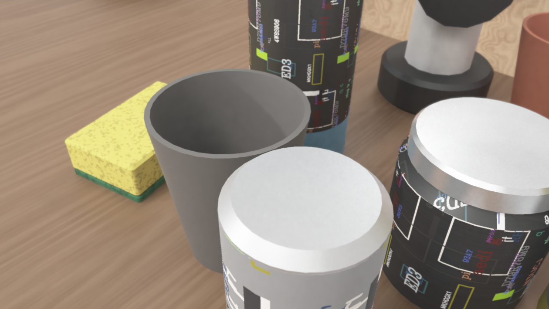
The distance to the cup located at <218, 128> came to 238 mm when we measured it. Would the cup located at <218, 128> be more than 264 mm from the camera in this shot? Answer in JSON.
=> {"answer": false}
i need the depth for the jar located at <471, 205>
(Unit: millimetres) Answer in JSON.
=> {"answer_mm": 171}
